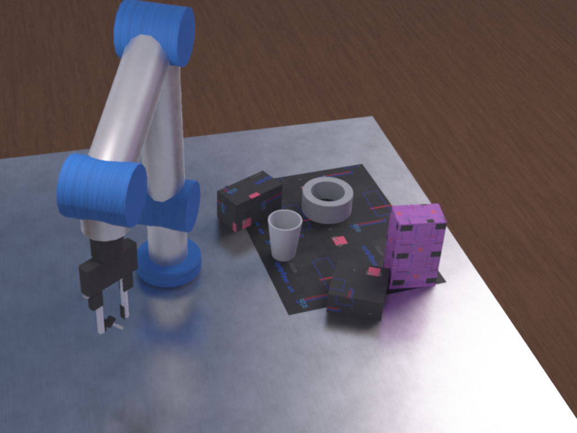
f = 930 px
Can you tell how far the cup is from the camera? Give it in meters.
1.87 m

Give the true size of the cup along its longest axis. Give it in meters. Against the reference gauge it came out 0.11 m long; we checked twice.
0.11 m

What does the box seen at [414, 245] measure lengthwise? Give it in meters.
0.18 m

